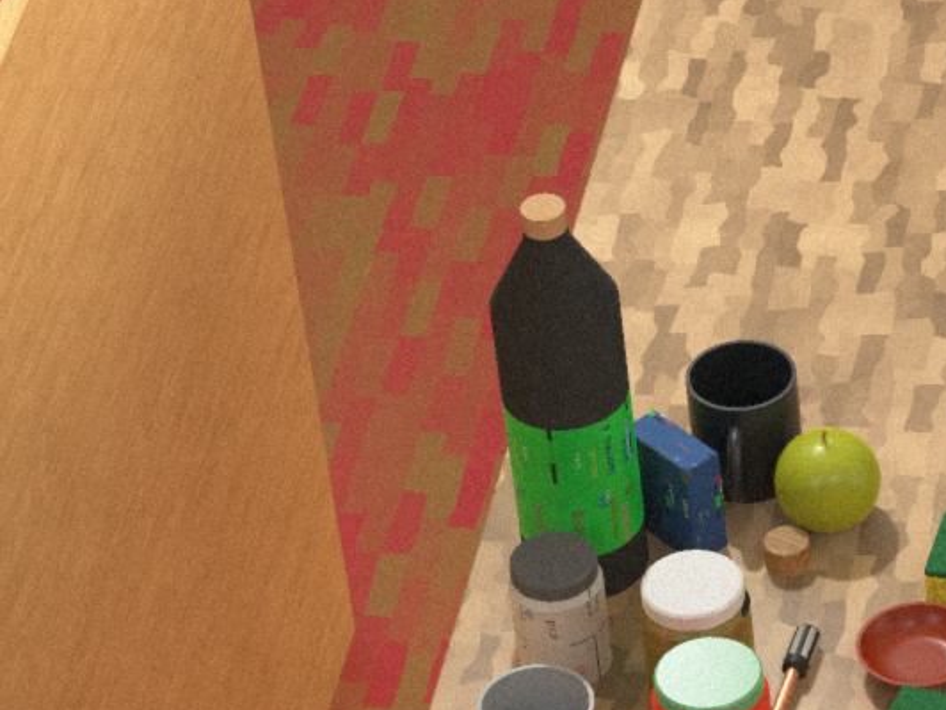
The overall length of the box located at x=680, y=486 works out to 9cm.
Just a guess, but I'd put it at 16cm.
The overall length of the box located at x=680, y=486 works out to 9cm.
